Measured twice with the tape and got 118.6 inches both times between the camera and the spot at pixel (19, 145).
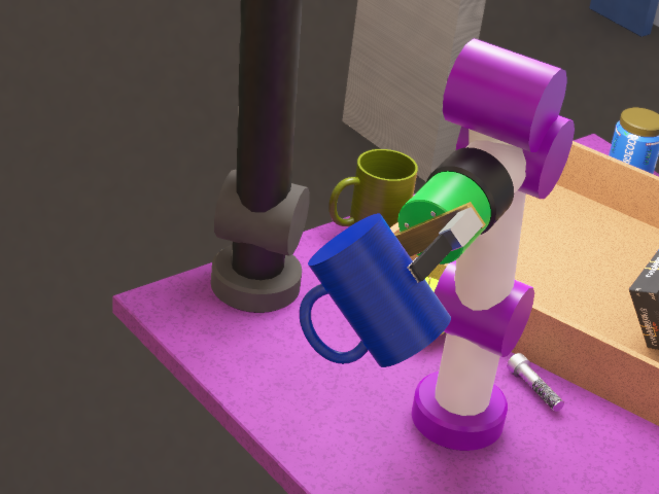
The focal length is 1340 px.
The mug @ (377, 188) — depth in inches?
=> 55.2 inches
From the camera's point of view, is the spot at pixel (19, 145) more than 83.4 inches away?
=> yes
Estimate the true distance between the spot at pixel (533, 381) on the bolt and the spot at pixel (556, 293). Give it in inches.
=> 6.7 inches
